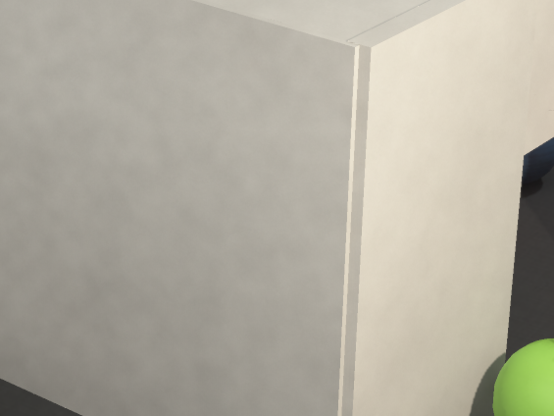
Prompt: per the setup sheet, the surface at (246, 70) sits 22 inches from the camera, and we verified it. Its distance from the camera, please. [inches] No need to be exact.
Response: 22 inches

